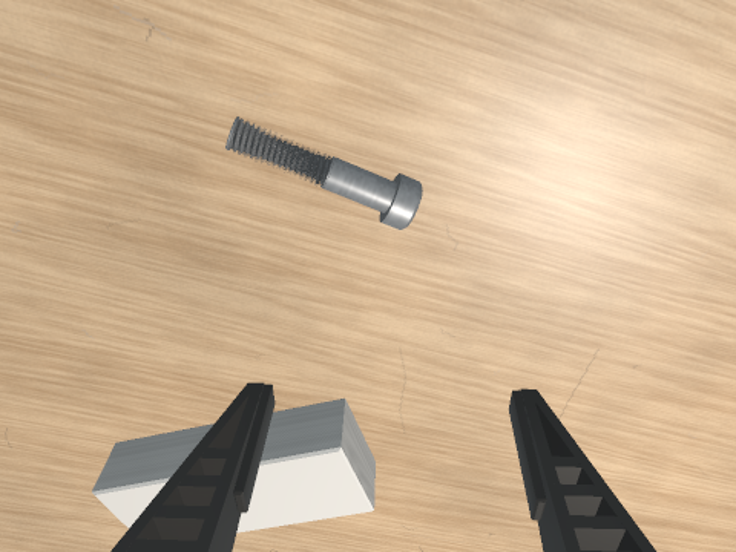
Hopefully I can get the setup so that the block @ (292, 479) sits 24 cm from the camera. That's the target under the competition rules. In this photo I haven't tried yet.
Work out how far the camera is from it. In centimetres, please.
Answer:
Around 17.2 cm.
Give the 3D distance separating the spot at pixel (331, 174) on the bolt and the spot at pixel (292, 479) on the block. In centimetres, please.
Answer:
10 cm or so.
